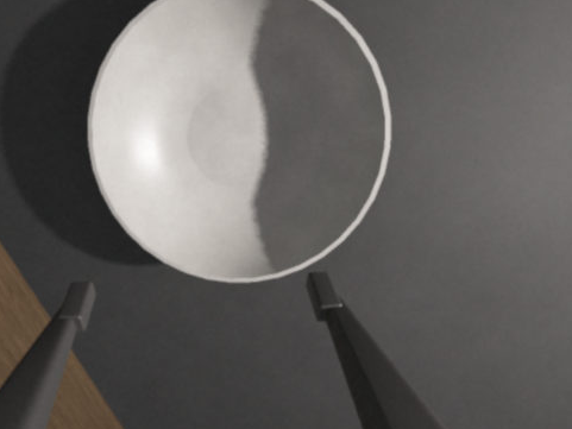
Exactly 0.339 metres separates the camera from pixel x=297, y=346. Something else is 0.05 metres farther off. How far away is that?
0.389 metres
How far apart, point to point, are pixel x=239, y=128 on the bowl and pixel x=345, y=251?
0.128 metres
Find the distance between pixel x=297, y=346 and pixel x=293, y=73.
0.226 metres
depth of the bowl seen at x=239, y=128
0.278 metres
